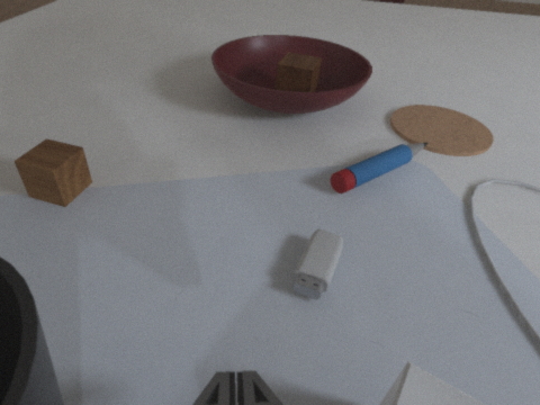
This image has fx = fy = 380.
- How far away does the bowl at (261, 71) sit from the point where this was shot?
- 427 mm
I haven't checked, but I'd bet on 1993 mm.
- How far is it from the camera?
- 427 mm
